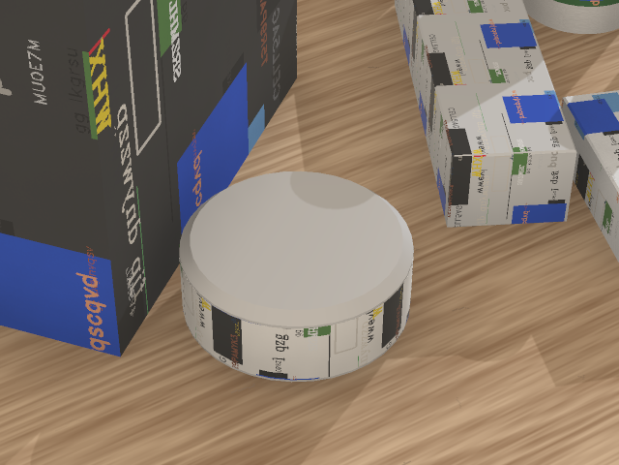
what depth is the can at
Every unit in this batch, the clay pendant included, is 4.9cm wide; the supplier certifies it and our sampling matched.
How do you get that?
Real size ≈ 8.2 cm
Edges: (181, 276), (411, 276)
Apparent size = 411 - 181 = 230 px
Focal length ≈ 1530 px
Distance from the camera = focal length · real size / apparent size = 1530 · 8.2 / 230 = 54.5 cm
